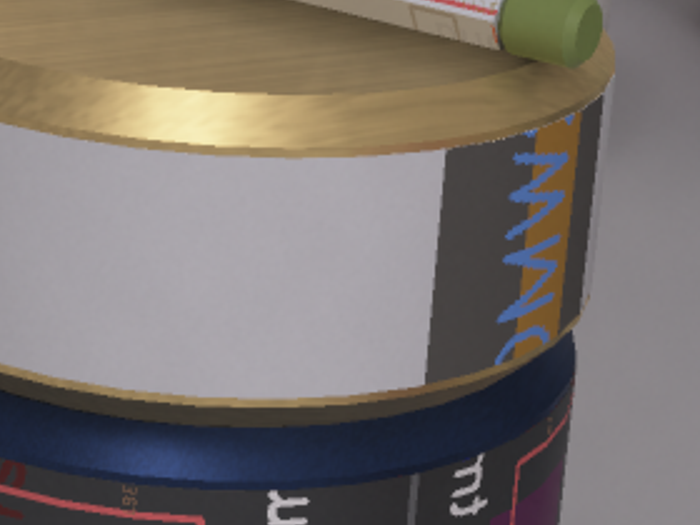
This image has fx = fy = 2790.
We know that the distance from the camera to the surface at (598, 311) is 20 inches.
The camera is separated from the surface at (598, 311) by 20 inches.
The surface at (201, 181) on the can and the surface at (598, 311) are 10 inches apart.
